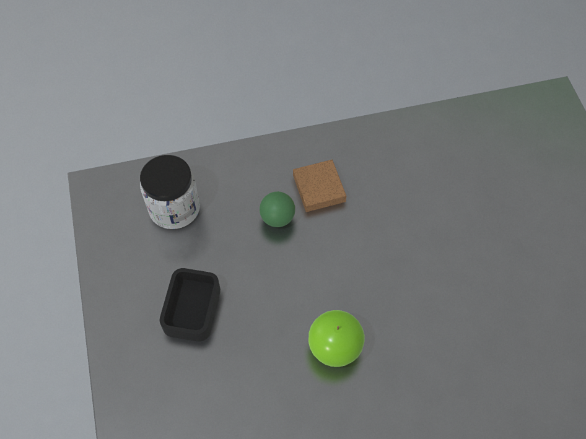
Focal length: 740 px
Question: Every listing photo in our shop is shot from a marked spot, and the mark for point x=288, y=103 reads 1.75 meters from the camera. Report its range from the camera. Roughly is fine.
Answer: Seen from the camera, point x=288, y=103 lies at a depth of 1.75 meters.

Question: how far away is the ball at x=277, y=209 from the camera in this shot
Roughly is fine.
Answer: The ball at x=277, y=209 is at a depth of 0.84 meters.

